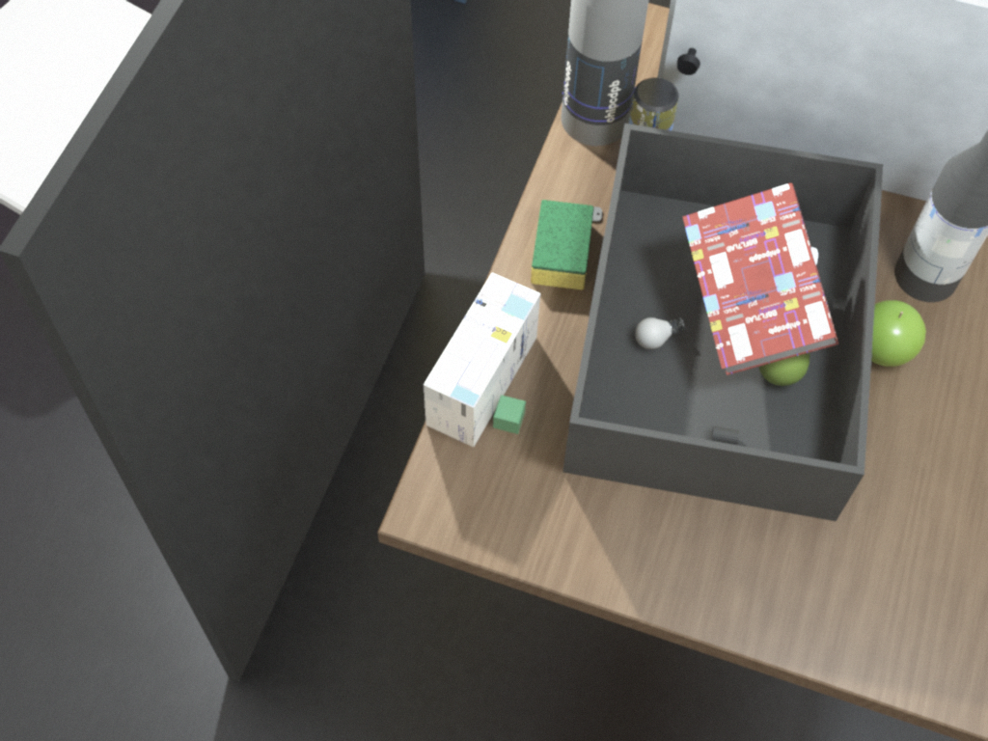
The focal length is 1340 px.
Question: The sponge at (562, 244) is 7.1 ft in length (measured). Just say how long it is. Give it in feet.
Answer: 7.1 ft can't be right. It looks like about 0.3 ft.

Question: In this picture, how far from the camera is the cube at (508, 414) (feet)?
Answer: 4.8 ft.

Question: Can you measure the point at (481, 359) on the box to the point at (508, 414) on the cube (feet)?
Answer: 0.3 ft.

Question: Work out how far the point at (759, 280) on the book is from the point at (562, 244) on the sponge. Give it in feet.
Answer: 0.8 ft.

